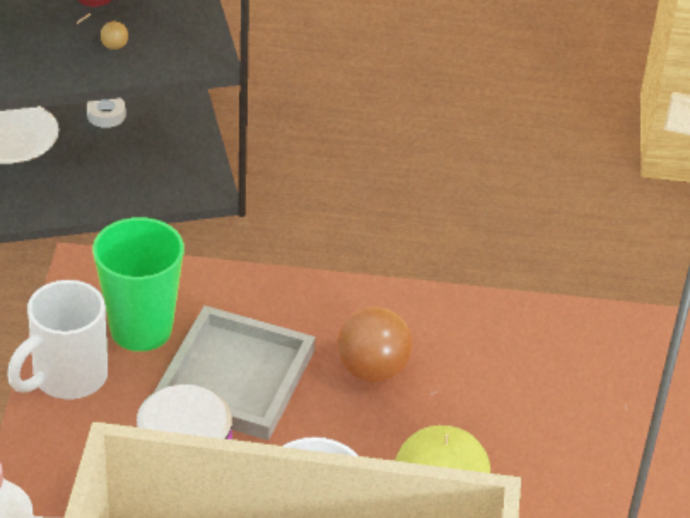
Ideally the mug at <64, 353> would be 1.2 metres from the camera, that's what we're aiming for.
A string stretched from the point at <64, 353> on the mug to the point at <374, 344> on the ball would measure 0.3 metres.
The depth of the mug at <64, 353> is 1.6 metres.
